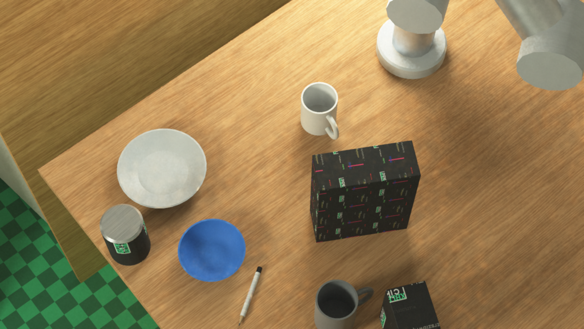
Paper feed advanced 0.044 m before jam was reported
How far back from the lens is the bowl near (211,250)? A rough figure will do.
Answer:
I'd estimate 1.8 m.
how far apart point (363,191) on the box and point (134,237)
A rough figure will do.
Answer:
Just about 0.4 m.
